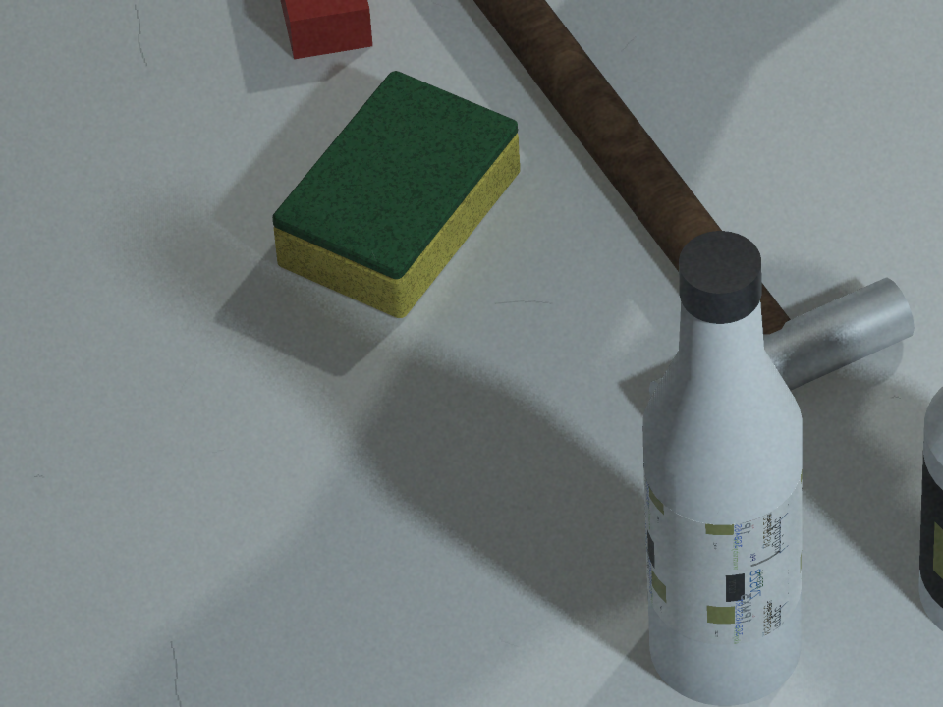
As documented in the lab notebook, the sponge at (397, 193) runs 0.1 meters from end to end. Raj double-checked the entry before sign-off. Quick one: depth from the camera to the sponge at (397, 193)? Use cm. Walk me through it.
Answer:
Actual size ≈ 10.0 cm, as given
Edges: (323, 285), (469, 101)
Size in pixels = √((469 - 323)² + (285 - 101)²) = 235 px
Focal length ≈ 5300 px
Depth = focal length · actual size / size in pixels = 5300 · 10.0 / 235 = 225.5 cm
